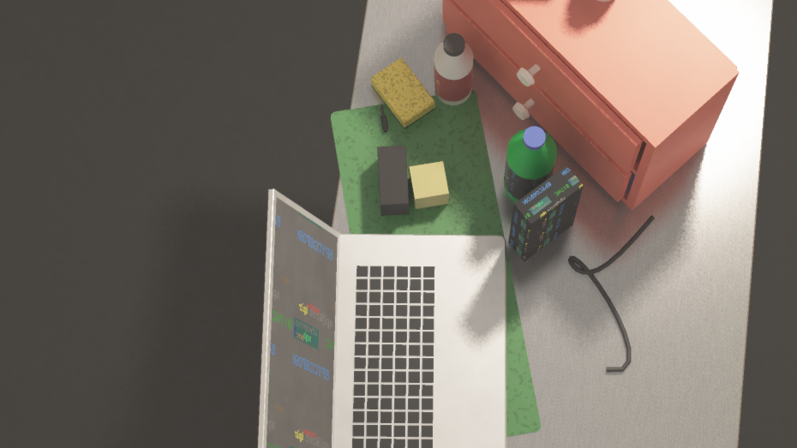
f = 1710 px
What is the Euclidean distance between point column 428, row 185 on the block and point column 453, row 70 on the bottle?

roughly 17 centimetres

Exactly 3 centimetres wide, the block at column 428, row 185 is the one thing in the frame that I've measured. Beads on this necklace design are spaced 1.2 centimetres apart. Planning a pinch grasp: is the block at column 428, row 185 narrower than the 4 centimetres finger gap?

yes

